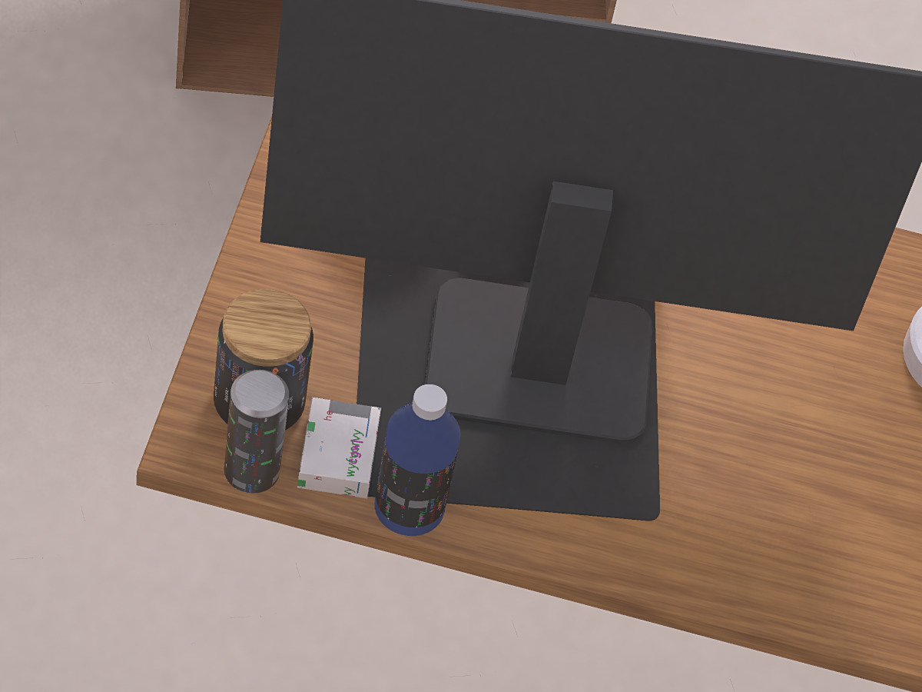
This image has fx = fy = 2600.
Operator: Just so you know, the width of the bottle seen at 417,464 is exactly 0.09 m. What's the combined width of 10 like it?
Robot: It works out to 0.9 m.
